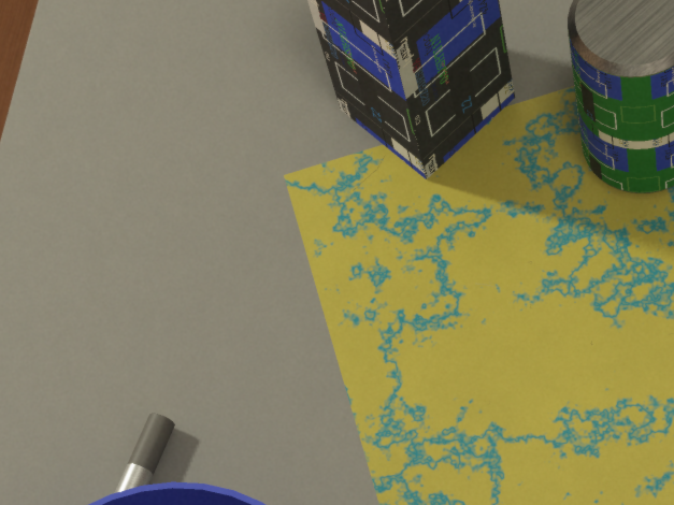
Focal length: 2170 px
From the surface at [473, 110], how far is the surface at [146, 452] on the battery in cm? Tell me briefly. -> Somewhere around 25.2 centimeters.
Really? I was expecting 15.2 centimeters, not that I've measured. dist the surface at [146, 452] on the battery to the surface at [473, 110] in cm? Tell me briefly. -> The distance is about 25.2 centimeters.
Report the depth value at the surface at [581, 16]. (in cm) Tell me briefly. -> It's 106.1 centimeters away.
